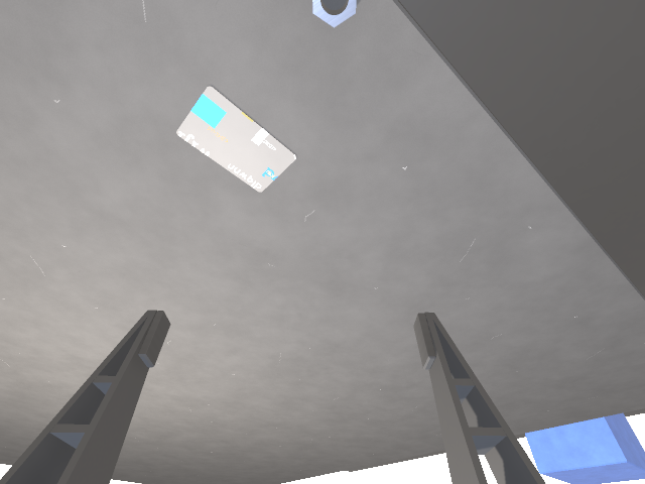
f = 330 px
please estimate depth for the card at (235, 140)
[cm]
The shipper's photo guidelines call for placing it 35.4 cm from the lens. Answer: 27.5 cm
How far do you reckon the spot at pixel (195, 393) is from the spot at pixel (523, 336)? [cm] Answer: 61.8 cm
